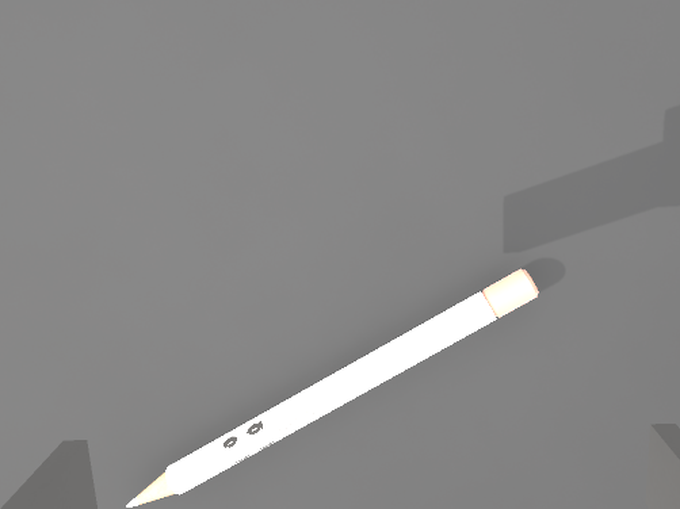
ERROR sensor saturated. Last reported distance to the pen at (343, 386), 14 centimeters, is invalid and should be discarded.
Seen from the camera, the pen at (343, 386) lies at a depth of 19 centimeters.
